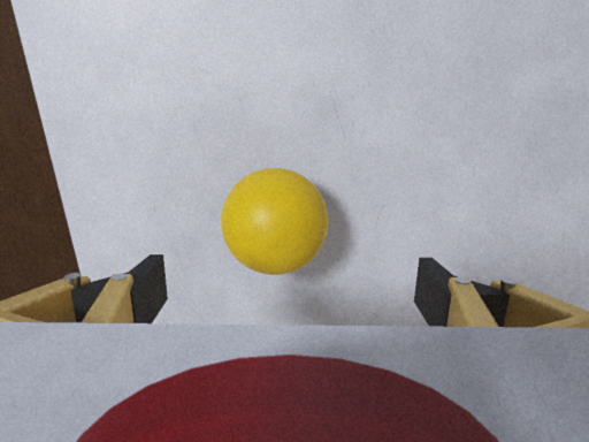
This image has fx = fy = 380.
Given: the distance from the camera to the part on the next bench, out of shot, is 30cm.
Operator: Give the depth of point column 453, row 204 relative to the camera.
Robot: 26.8cm, roughly.
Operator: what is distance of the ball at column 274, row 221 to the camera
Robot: Roughly 20.2cm from the viewpoint.
